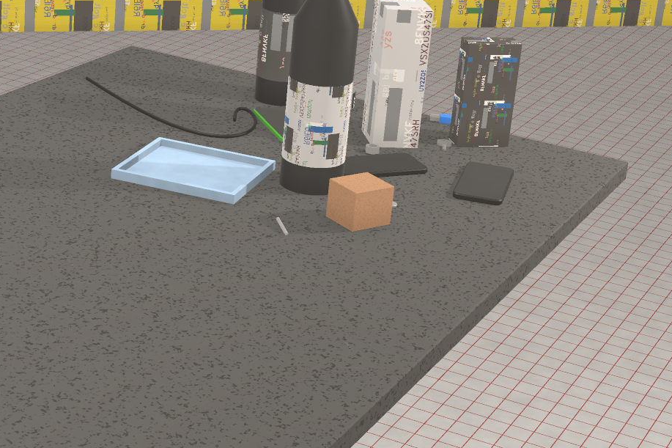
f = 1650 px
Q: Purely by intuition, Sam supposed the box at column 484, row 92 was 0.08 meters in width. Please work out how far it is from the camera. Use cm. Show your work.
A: Real size ≈ 9.3 cm
Edge pixels: (455, 88), (514, 96)
Size in pixels = √((514 - 455)² + (96 - 88)²) = 60 px
Depth = focal length · real size / size in pixels = 1650 · 9.3 / 60 = 255.8 cm
